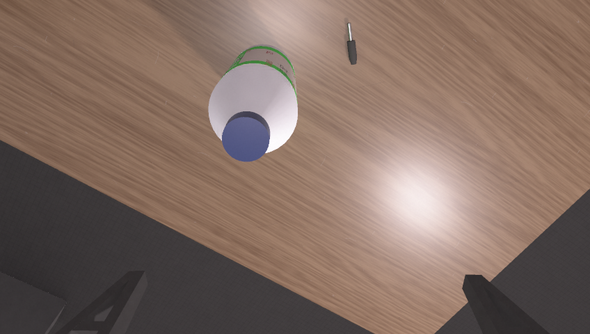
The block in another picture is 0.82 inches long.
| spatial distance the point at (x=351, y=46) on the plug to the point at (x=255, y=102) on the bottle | 7.2 inches. |
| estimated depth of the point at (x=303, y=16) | 16.1 inches. |
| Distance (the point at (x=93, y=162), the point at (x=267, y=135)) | 12.2 inches. |
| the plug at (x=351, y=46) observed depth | 16.3 inches. |
